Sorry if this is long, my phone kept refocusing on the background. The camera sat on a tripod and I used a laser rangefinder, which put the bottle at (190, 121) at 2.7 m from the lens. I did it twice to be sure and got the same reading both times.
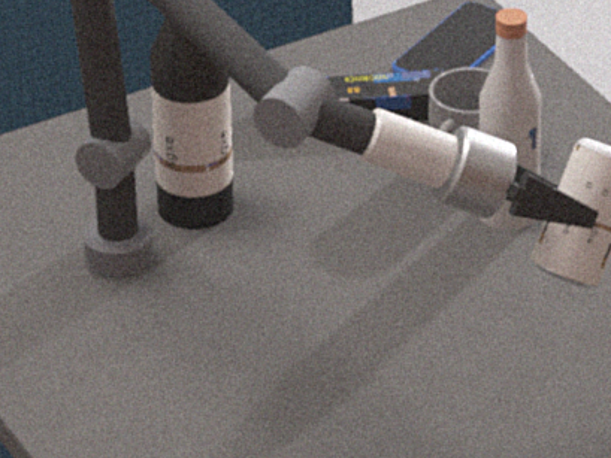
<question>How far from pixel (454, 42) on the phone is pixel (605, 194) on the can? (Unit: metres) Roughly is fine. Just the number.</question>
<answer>0.5</answer>
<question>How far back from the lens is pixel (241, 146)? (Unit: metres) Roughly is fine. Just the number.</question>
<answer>2.8</answer>
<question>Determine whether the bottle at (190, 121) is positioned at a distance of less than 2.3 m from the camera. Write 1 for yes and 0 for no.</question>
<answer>0</answer>
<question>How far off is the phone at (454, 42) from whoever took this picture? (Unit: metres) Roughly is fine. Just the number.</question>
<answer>2.9</answer>
